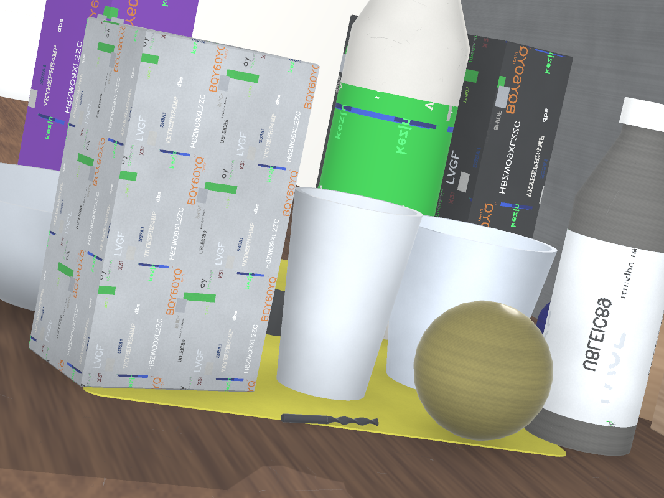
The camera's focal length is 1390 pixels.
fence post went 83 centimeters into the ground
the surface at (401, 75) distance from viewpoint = 83.9 centimeters
